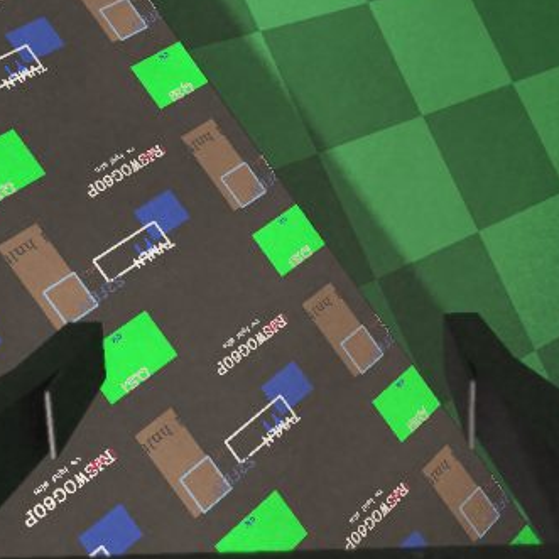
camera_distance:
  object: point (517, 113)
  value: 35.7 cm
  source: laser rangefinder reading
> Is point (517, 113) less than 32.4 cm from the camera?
No.
